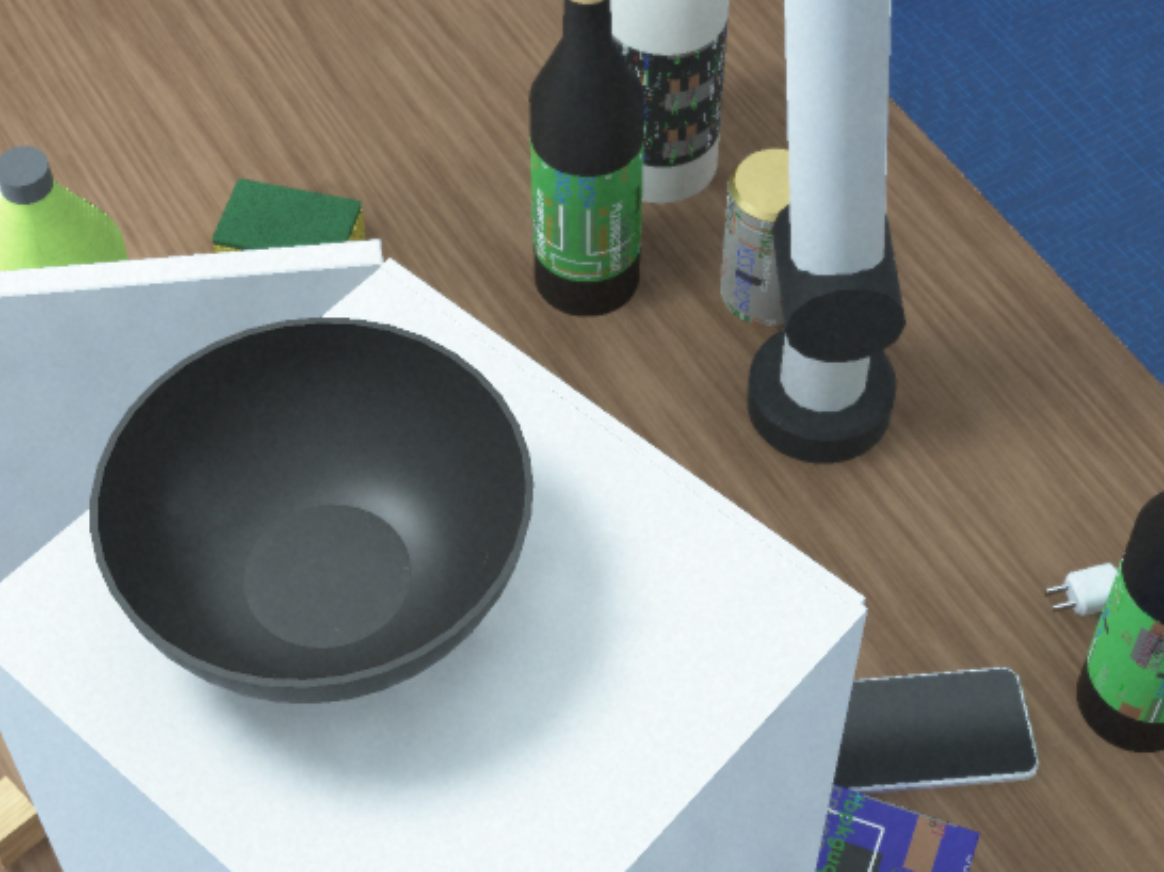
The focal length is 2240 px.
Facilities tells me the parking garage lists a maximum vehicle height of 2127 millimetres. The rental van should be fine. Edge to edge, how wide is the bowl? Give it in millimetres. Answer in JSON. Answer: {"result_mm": 161}
